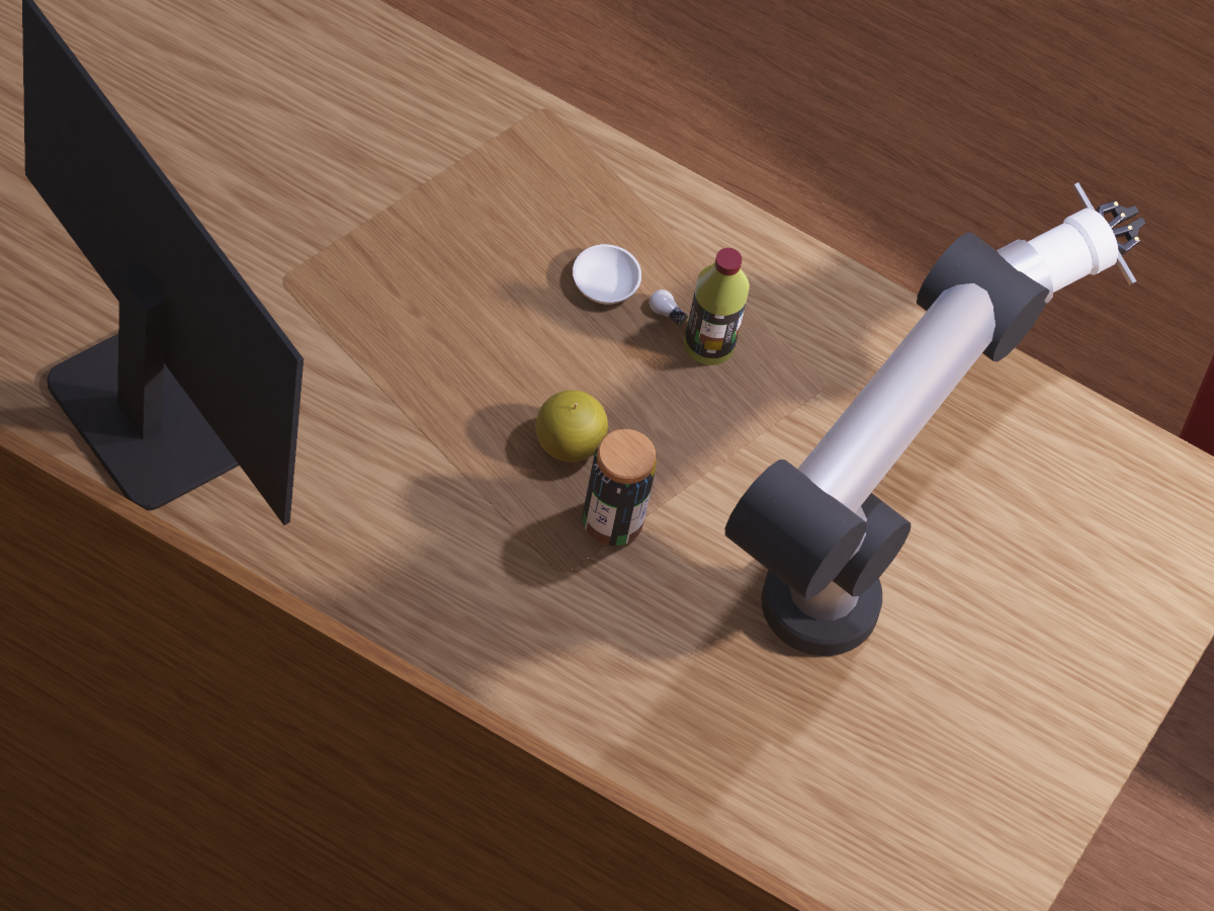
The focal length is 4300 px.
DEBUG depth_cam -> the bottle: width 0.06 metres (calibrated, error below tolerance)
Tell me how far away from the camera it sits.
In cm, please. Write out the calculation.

Physical size ~ 6.0 cm (as stated)
Edge pixels: (693, 300), (742, 312)
Apparent size = sqrt((742 - 693)**2 + (312 - 300)**2) = 50 px
Distance from the camera = focal length * physical size / apparent size = 4300 * 6.0 / 50 = 516.0 cm
